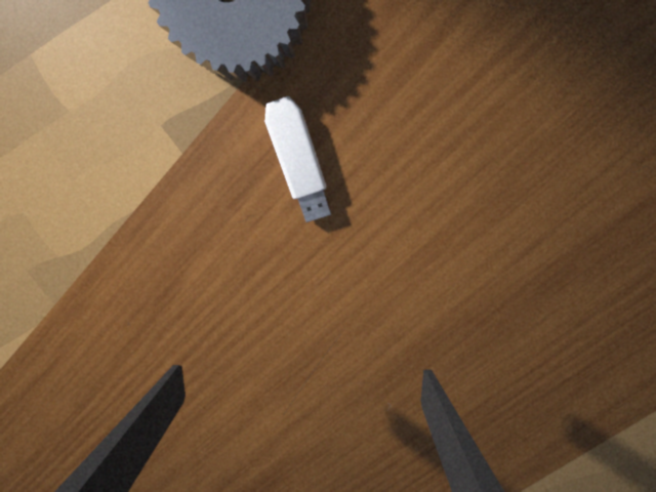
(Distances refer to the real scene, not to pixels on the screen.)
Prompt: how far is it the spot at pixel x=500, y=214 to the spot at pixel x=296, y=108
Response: Looks like 106 mm.

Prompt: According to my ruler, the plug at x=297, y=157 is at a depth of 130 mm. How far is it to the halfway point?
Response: Going by the figure you gave, it's 65 mm.

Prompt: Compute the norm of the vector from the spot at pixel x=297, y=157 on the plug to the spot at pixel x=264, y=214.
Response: Straight line: 32 mm.

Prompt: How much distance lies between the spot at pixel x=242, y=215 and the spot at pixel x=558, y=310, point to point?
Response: It comes to 166 mm.

